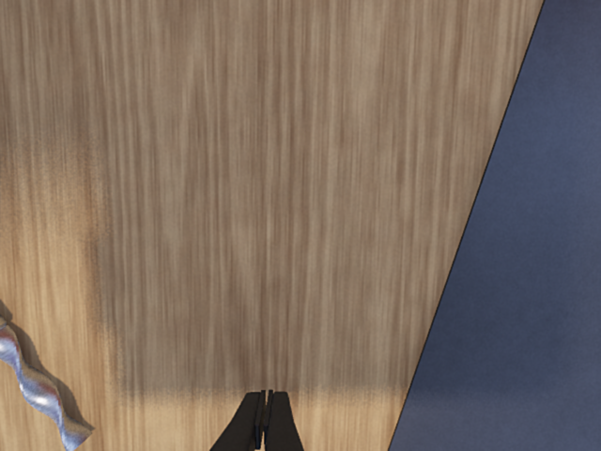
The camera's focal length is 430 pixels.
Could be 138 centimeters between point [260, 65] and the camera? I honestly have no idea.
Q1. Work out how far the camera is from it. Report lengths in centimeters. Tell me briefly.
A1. The camera is separated from point [260, 65] by 10 centimeters.

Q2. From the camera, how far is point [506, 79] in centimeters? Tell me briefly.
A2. The z-distance from the camera to point [506, 79] is 10 centimeters.

